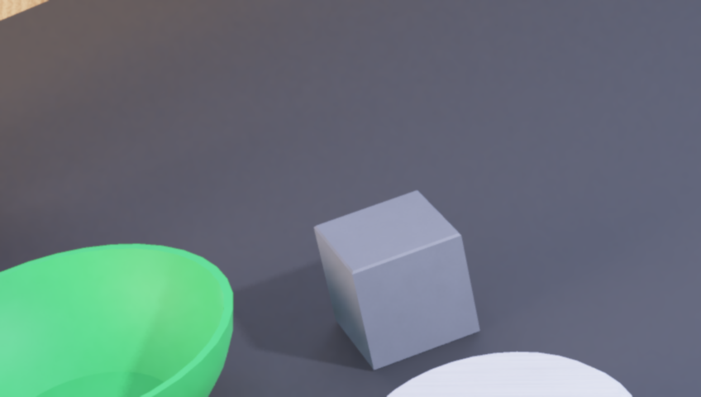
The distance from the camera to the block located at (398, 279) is 66.1 cm.
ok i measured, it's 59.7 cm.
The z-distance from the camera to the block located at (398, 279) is 59.7 cm.
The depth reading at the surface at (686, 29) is 77.8 cm.
